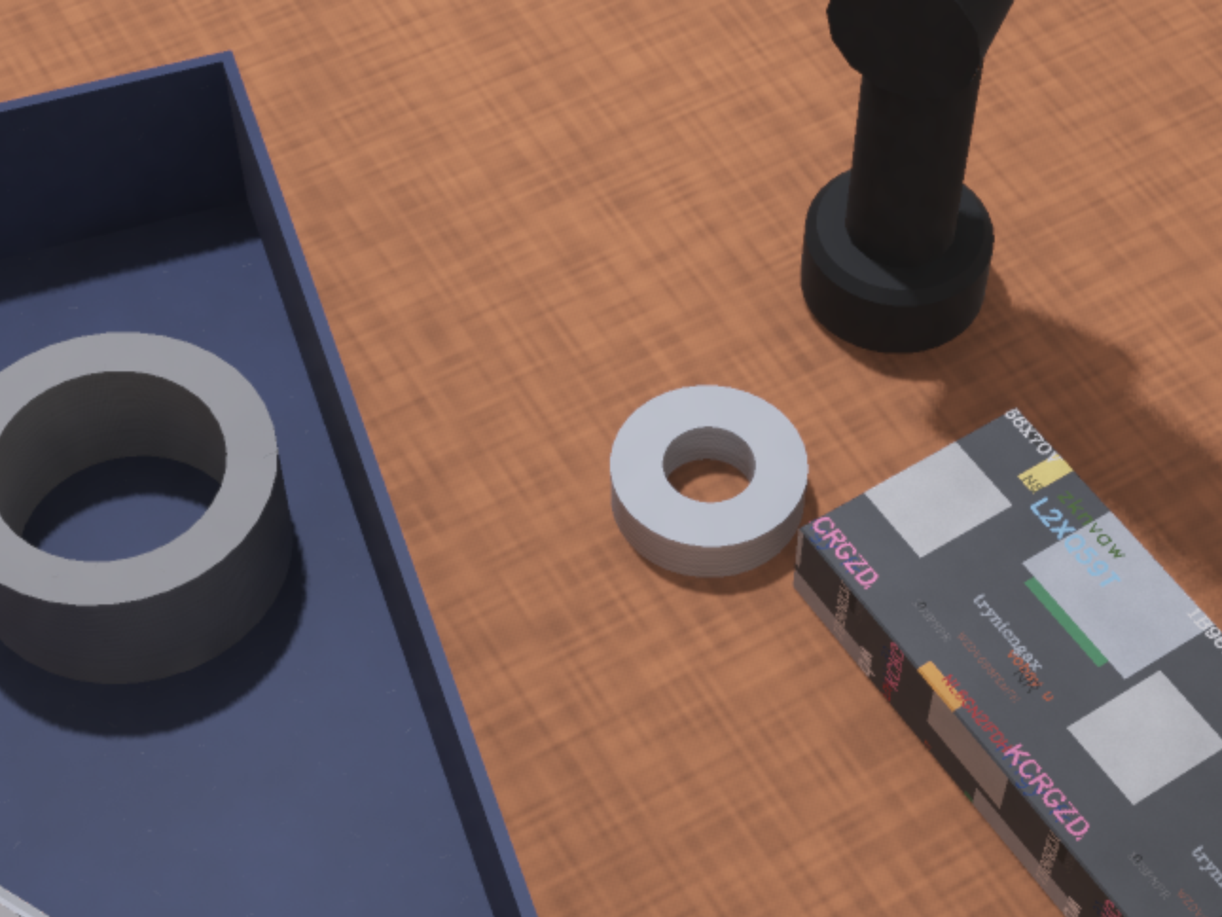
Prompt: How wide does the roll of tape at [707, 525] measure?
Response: 7 centimeters

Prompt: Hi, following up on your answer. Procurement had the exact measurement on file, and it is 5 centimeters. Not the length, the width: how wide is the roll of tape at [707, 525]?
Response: 5 centimeters

